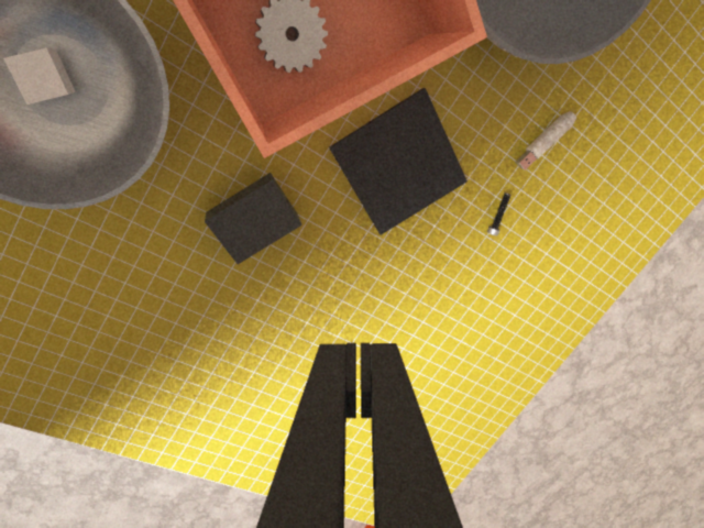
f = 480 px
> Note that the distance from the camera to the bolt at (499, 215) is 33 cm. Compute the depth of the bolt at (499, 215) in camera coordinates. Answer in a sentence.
That's given as 33 cm.
